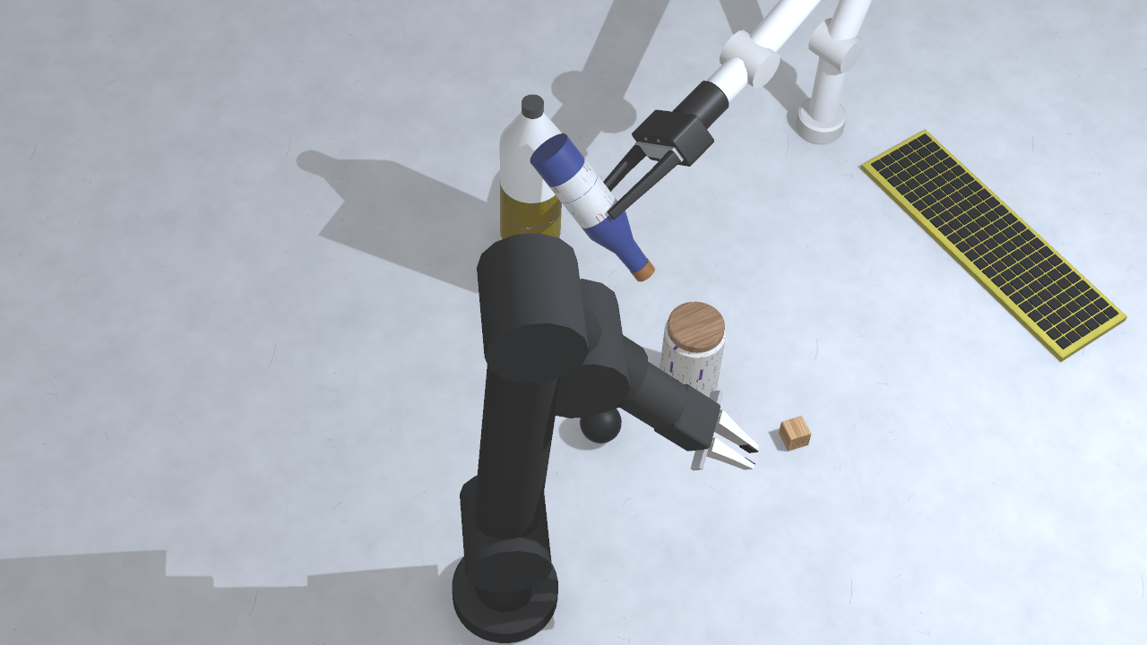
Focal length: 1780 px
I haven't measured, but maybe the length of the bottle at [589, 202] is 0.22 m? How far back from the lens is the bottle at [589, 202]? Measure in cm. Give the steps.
True size ≈ 23.8 cm
Edge pixels: (543, 142), (648, 277)
Size in pixels = √((648 − 543)² + (277 − 142)²) = 171 px
Depth = focal length × true size / size in pixels = 1780 × 23.8 / 171 = 247.7 cm
